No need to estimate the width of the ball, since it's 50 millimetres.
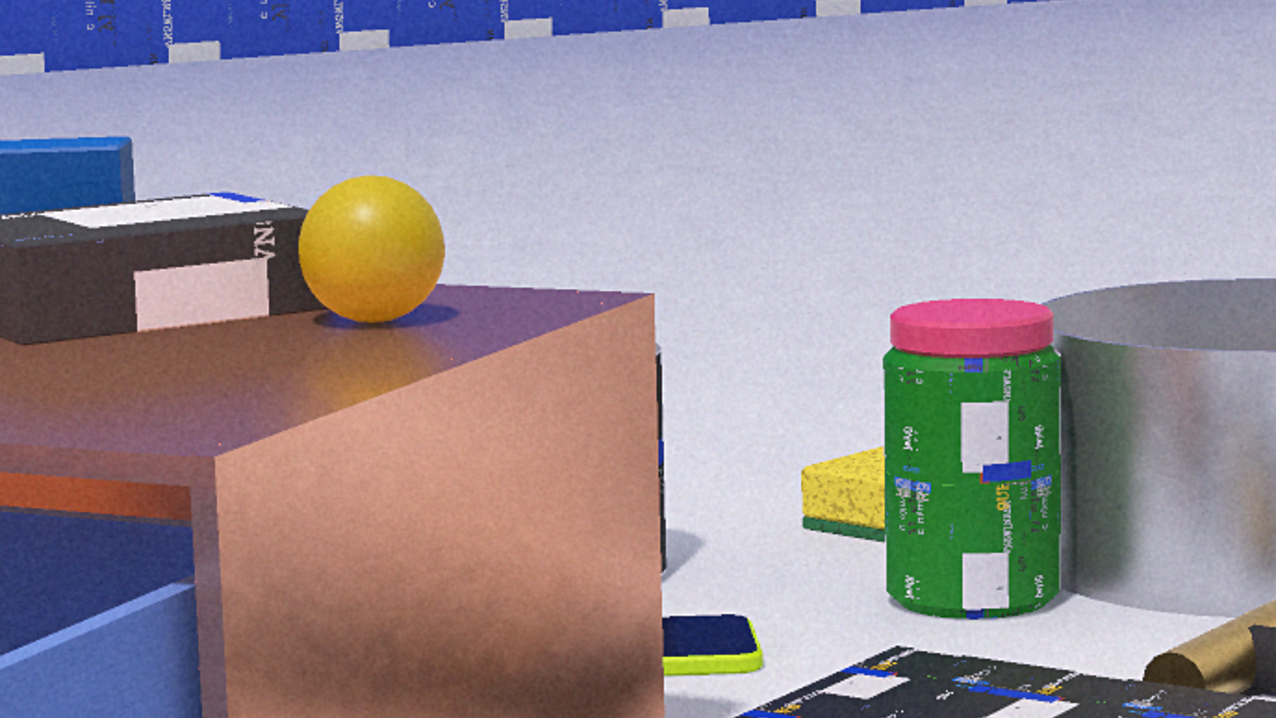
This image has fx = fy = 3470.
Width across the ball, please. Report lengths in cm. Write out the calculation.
True span = 5.0 cm (as stated)
Answer: 5.0 cm
